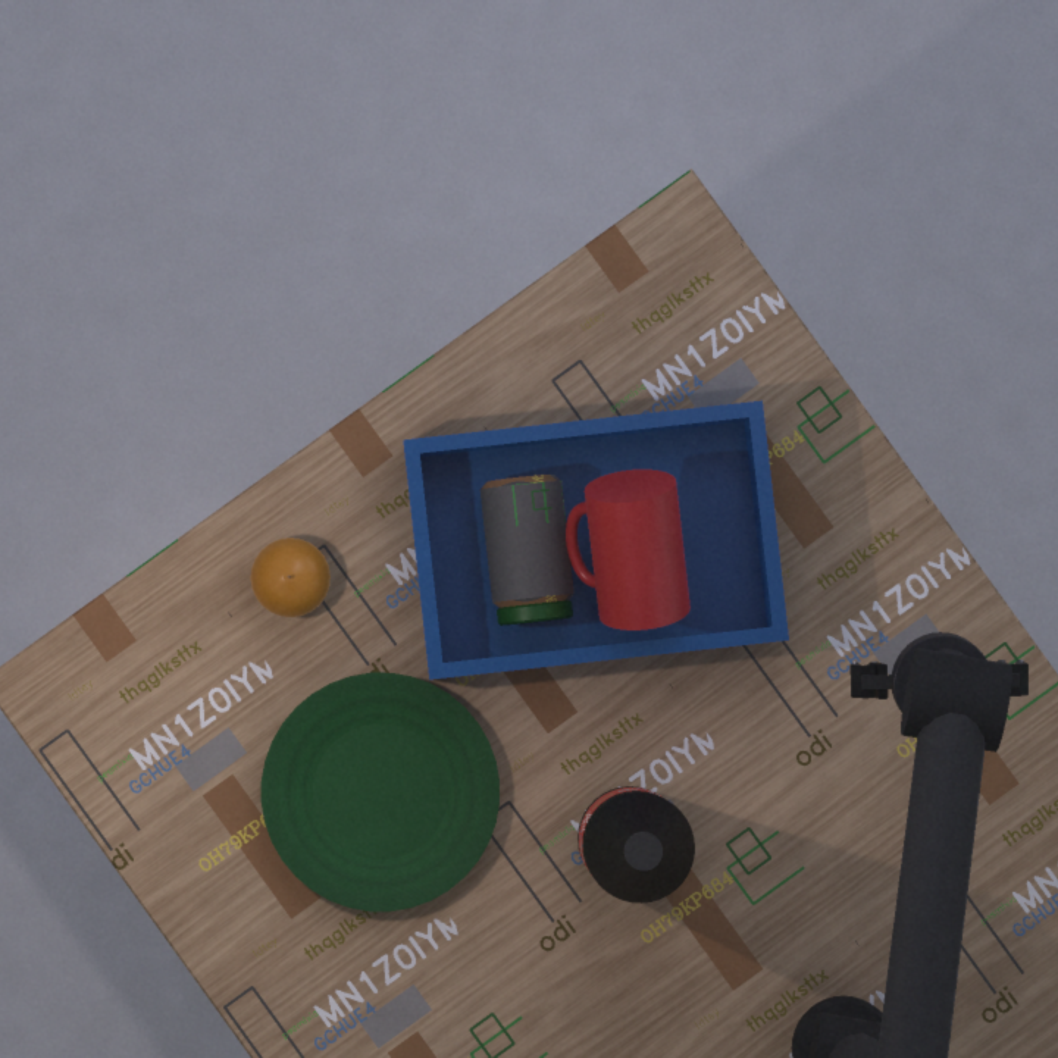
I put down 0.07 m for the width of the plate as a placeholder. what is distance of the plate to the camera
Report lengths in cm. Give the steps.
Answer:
Physical span ≈ 19.8 cm
Opposite edges: (262, 792), (498, 792)
Apparent span = 498 − 262 = 236 px
Focal length ≈ 5200 px
Depth = focal length × physical span ÷ apparent span = 5200 × 19.8 ÷ 236 = 436.3 cm
